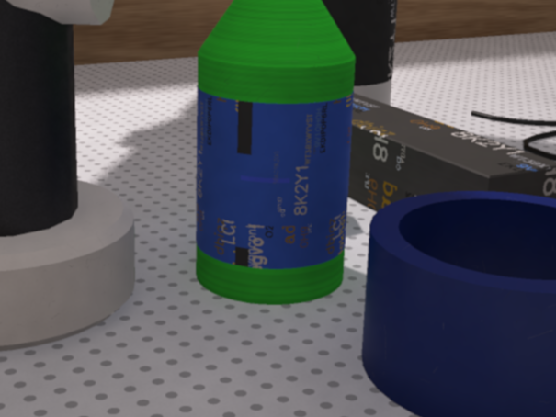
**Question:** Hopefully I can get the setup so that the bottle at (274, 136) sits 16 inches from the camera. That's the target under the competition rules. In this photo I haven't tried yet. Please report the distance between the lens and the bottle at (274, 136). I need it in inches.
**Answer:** 13.7 inches

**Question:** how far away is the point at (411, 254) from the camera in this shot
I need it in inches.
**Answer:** 11.5 inches

